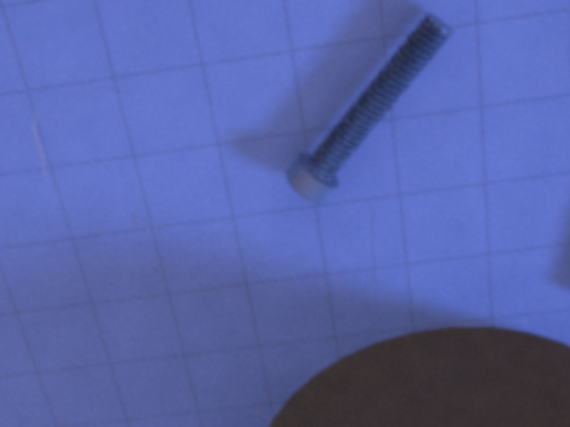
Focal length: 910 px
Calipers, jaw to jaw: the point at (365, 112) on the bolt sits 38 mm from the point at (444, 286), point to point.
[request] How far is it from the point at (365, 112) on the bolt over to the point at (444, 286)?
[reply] 38 mm
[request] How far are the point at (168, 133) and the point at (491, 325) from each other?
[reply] Straight line: 64 mm.
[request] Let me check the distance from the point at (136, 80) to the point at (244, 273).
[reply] It comes to 38 mm.
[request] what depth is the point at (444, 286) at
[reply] 153 mm.
